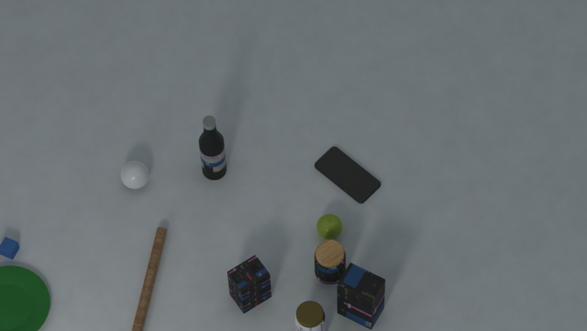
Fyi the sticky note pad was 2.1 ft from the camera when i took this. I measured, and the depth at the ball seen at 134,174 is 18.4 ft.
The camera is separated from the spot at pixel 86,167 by 18.7 ft.
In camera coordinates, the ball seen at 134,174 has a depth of 18.4 ft.
